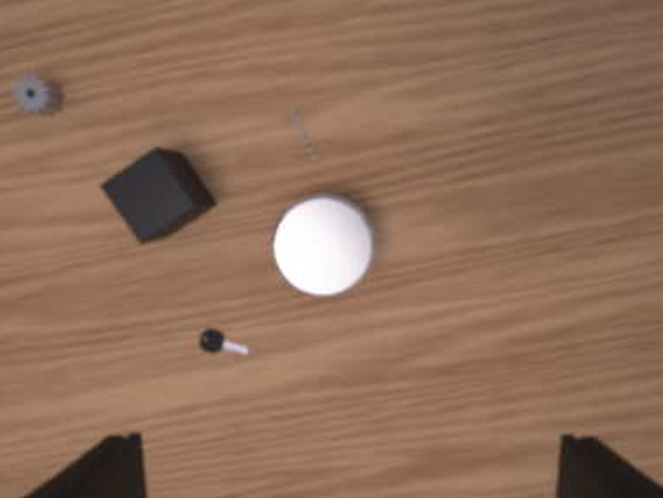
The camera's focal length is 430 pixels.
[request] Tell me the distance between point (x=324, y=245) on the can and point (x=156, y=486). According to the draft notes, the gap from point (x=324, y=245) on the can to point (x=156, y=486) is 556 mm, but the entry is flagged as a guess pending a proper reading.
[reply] 294 mm
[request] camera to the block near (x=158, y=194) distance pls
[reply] 326 mm
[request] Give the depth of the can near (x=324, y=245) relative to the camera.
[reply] 343 mm
